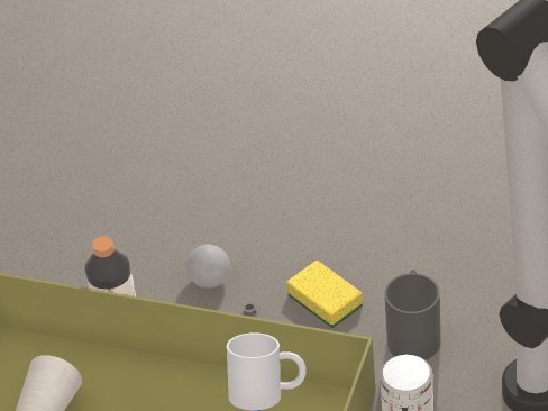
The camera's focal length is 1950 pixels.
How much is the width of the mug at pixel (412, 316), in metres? The mug at pixel (412, 316): about 0.08 m.
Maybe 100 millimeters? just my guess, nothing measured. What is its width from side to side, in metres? Close to 0.08 m.
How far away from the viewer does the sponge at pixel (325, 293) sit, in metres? The depth is 2.95 m.
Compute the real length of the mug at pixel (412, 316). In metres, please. 0.12 m.
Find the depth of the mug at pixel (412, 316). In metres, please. Estimated at 2.83 m.
